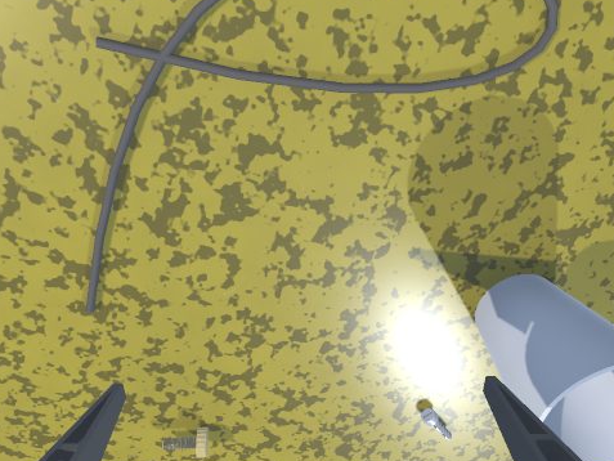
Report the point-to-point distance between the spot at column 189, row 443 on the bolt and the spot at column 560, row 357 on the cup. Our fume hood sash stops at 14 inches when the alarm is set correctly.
9 inches
